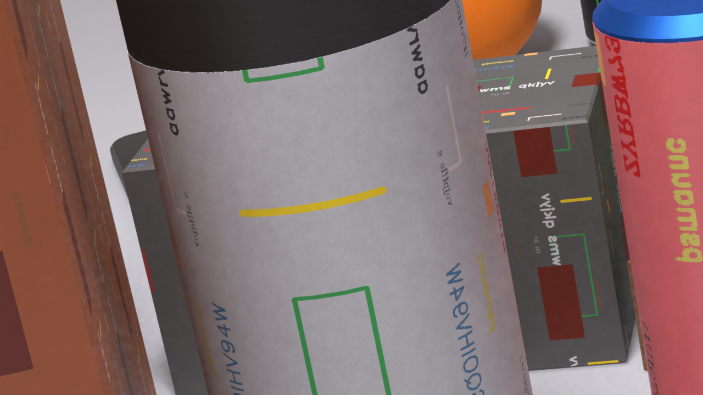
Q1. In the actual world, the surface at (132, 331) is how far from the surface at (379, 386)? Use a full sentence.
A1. Measured in 3D, the distance from the surface at (132, 331) to the surface at (379, 386) is 12.7 centimeters.

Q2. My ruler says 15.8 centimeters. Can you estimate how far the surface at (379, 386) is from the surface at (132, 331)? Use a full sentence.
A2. A string stretched from the surface at (132, 331) to the surface at (379, 386) would measure 15.8 centimeters.

